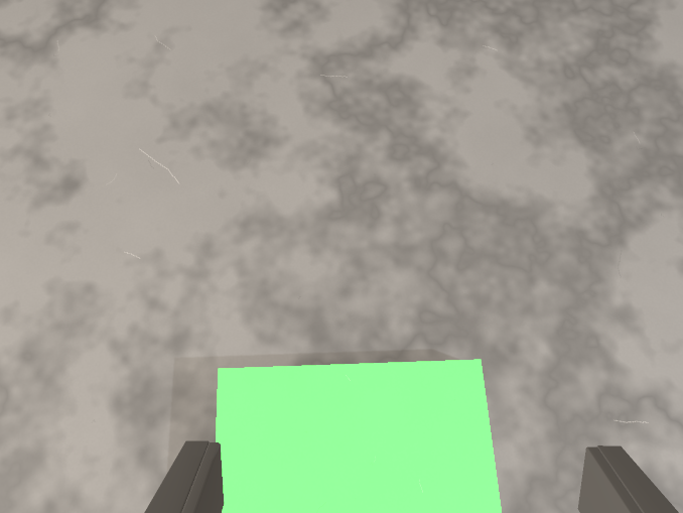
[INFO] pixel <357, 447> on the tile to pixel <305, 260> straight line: 7 cm
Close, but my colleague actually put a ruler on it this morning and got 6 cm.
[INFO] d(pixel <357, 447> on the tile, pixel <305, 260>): 6 cm
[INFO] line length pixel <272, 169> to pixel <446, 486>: 11 cm
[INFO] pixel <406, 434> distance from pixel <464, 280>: 5 cm
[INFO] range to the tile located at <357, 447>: 16 cm
